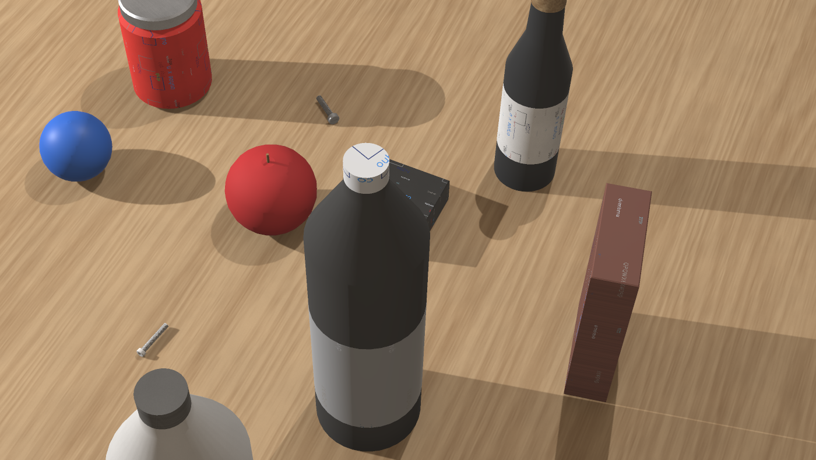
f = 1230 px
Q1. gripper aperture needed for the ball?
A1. Approx. 6.5 cm.

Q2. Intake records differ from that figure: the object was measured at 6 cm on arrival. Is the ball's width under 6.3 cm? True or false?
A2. True.

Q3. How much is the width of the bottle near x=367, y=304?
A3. Approx. 7.8 cm.

